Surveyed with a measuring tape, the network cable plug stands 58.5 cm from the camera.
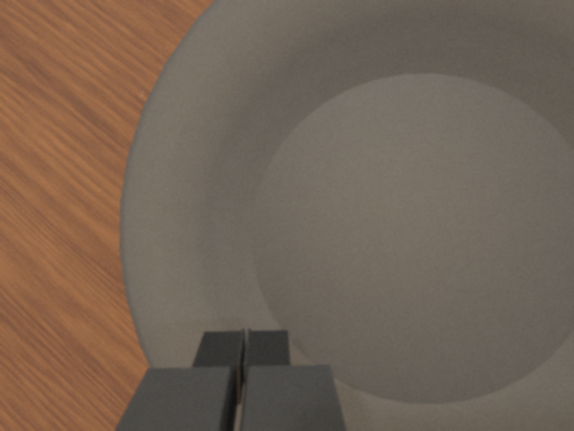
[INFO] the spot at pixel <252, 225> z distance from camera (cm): 15
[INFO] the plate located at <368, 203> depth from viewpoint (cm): 13.7
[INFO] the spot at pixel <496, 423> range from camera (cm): 12.8
